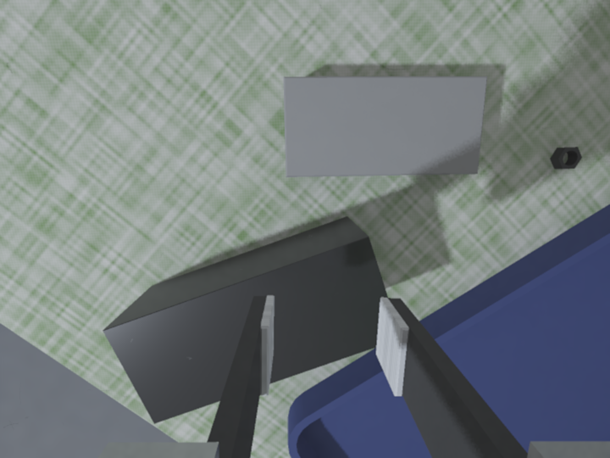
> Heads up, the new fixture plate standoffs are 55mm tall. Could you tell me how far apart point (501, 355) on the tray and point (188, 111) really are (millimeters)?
about 258mm
